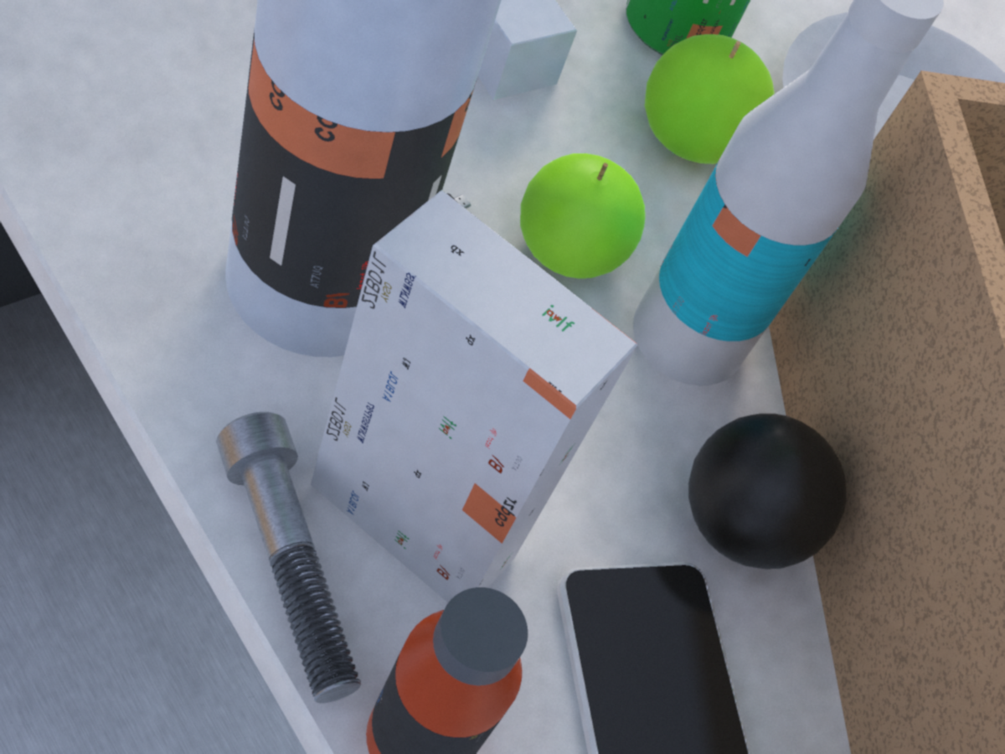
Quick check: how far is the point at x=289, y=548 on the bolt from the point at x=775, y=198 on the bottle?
approx. 24.6 centimeters
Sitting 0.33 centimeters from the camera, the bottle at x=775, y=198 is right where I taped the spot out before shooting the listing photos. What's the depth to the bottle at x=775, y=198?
That 0.33 centimeters doesn't fit this picture. I'd estimate 56.1 centimeters.
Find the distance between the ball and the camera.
approx. 57.3 centimeters
